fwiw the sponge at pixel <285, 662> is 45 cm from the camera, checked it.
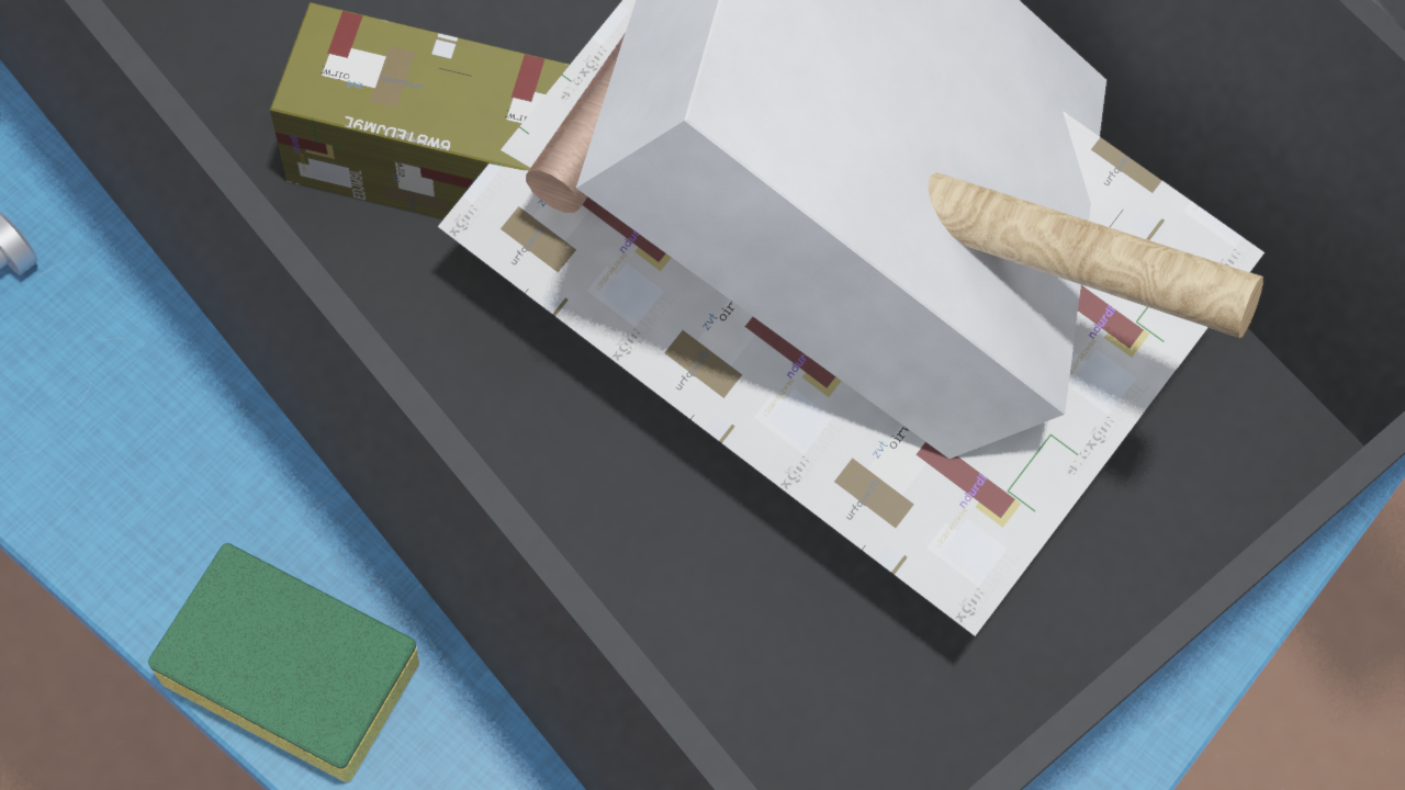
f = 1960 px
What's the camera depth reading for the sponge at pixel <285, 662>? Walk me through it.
Depth ≈ 45.0 cm (from the question)
So the depth is 45.0 cm.
